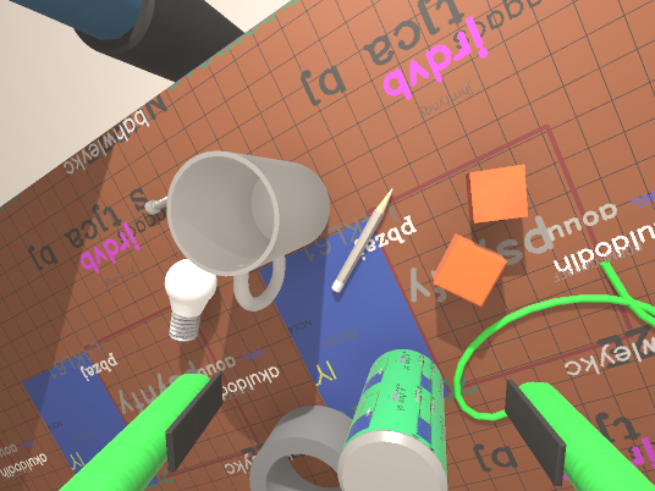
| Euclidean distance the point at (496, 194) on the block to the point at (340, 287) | 145 mm |
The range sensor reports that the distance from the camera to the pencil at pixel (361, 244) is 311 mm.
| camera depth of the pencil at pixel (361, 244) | 311 mm |
